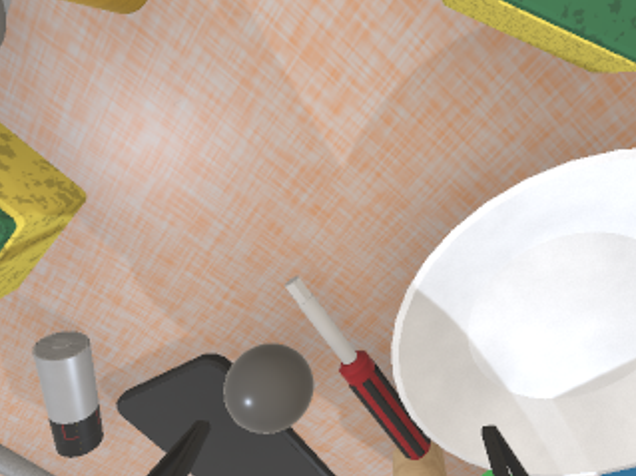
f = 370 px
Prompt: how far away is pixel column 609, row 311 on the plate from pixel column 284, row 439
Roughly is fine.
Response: 18 cm

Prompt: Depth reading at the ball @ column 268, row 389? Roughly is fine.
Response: 15 cm

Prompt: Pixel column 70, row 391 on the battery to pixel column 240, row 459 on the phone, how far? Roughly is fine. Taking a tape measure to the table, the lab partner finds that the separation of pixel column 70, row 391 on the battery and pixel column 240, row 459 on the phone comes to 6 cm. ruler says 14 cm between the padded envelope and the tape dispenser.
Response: 6 cm

